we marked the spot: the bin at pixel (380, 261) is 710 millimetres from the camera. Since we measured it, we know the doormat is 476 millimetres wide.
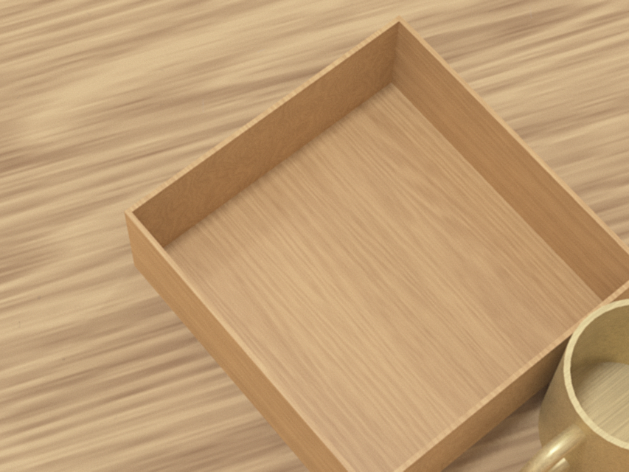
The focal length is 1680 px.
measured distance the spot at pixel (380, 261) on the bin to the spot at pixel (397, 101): 78 millimetres.
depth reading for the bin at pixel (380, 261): 710 millimetres.
